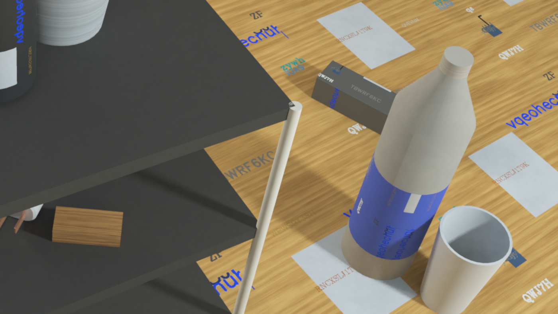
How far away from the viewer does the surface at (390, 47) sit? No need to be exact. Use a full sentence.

The camera sees the surface at (390, 47) at a depth of 1.43 meters.

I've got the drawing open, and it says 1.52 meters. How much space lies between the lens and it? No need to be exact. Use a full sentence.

The distance from the camera to the surface at (390, 47) is 1.52 meters.

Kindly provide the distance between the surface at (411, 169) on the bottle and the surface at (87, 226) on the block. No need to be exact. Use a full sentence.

Measured in 3D, the distance from the surface at (411, 169) on the bottle to the surface at (87, 226) on the block is 0.41 meters.

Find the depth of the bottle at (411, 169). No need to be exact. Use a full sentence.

The camera is separated from the bottle at (411, 169) by 1.06 meters.

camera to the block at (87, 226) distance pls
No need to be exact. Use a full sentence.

The depth of the block at (87, 226) is 0.78 meters.

